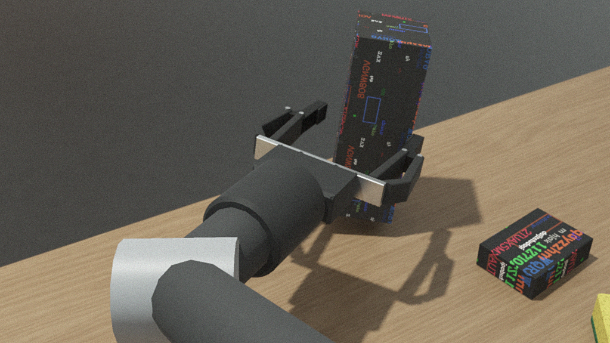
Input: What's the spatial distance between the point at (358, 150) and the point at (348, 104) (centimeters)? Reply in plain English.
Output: approx 5 cm
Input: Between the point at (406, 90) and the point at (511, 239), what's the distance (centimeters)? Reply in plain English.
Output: The distance is about 18 cm.
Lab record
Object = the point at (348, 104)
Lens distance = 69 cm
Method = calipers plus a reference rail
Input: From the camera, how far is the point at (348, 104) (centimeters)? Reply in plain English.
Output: The depth is 69 cm.
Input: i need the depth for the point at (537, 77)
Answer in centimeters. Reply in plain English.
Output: The depth is 310 cm.
